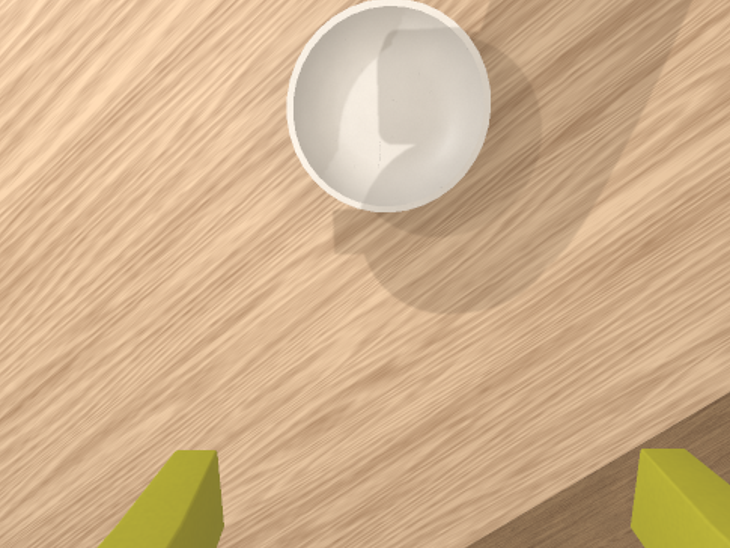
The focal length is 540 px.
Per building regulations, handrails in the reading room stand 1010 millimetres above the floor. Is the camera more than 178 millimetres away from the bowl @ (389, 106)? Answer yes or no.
Yes
